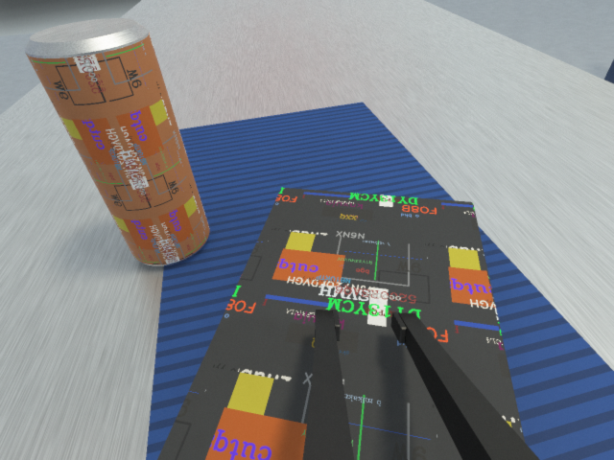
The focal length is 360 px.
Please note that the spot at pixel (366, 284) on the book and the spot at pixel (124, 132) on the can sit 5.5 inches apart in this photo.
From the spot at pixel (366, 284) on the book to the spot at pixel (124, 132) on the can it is 5.5 inches.
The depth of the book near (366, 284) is 7.2 inches.
